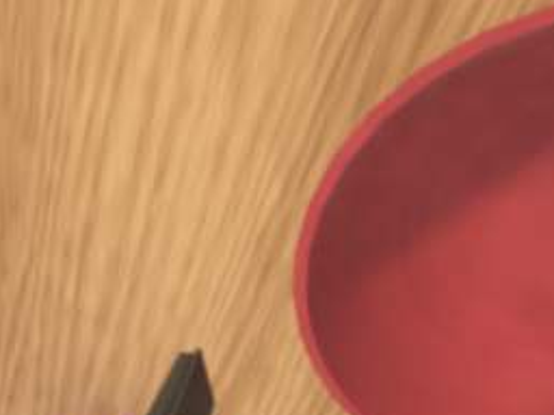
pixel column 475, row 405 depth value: 19 centimeters
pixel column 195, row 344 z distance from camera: 22 centimeters
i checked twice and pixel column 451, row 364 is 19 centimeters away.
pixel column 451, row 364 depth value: 19 centimeters
